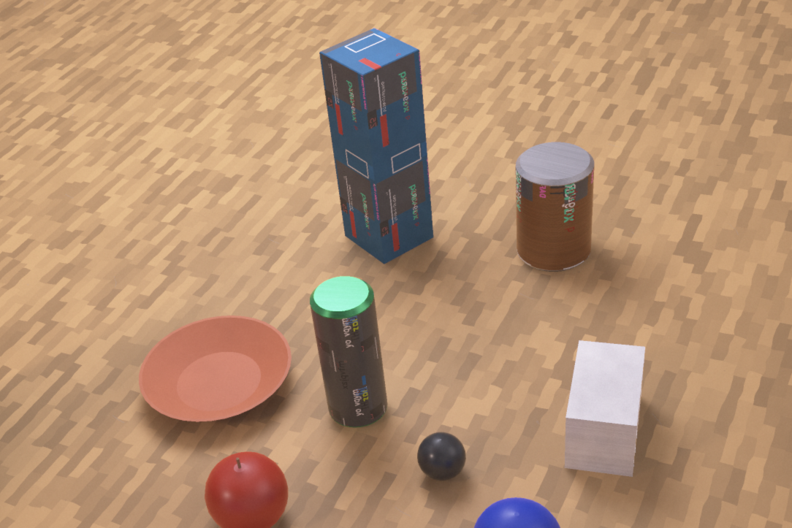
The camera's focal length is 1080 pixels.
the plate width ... 14.3 cm.
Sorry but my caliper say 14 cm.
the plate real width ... 14 cm.
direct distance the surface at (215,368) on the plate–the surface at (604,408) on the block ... 36.3 cm.
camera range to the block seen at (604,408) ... 83 cm.
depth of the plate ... 100.4 cm.
